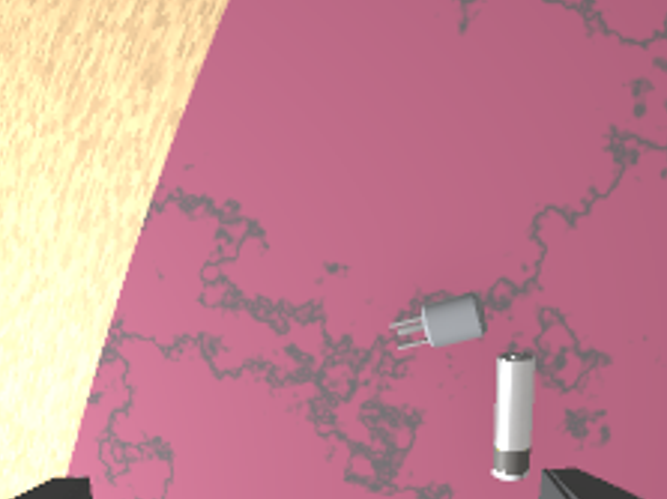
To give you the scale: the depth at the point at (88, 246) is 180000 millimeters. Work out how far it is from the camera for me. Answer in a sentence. About 1260 millimeters, going by the photo. Is 180000 millimeters a typo?
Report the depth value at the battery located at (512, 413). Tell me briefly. Roughly 335 millimeters.
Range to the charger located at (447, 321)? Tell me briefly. Maybe 335 millimeters.
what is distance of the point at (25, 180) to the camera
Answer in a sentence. It's 1292 millimeters away.
